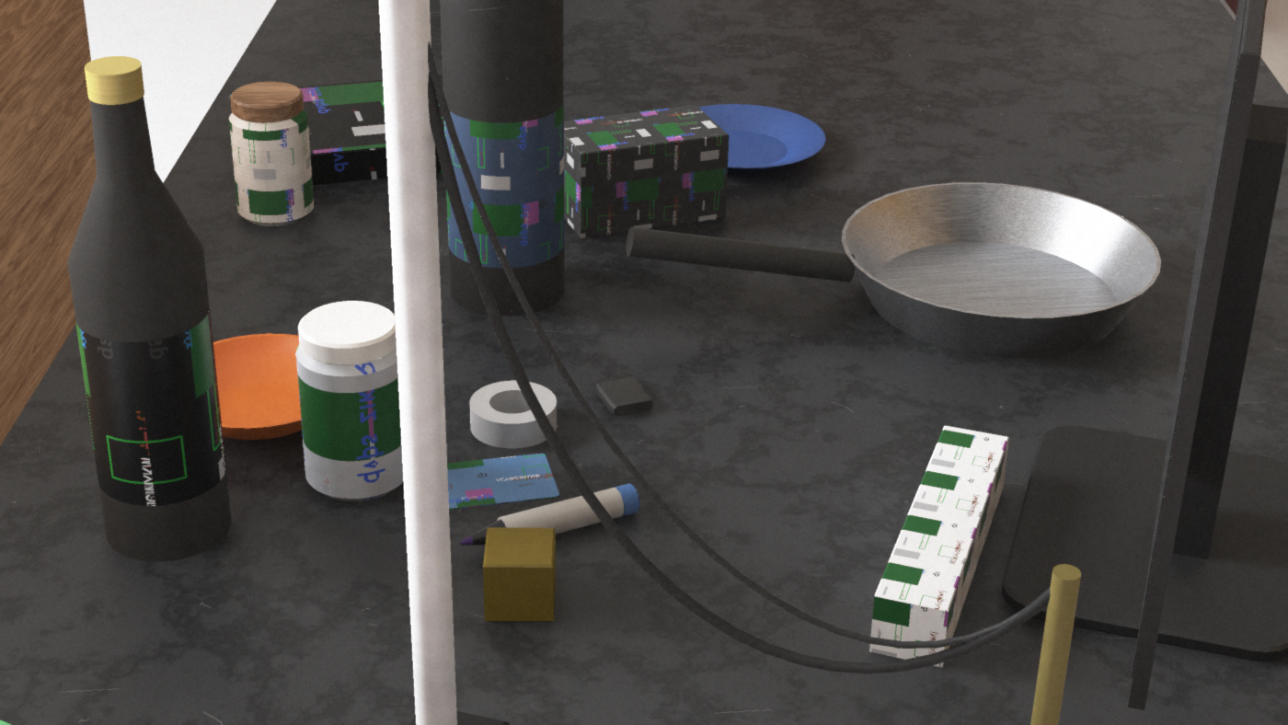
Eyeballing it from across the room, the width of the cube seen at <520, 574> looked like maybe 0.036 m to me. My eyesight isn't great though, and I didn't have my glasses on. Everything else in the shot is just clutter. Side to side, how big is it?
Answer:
roughly 0.041 m
